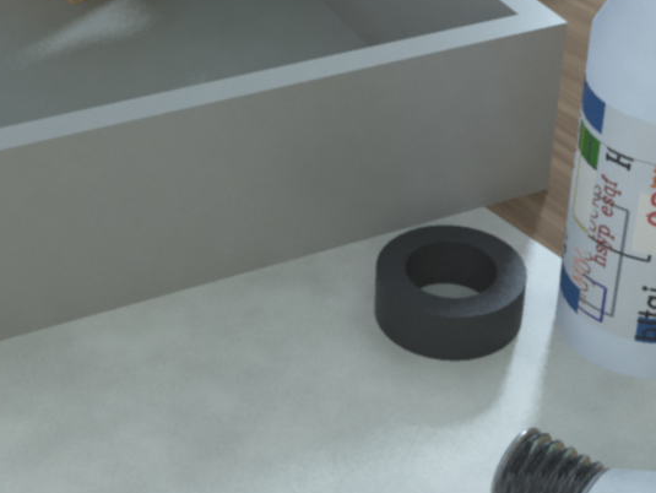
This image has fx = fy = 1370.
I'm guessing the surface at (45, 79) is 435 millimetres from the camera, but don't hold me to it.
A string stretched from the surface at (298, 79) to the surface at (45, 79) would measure 185 millimetres.
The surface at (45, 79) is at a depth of 612 millimetres.
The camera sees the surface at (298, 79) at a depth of 469 millimetres.
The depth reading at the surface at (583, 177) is 438 millimetres.
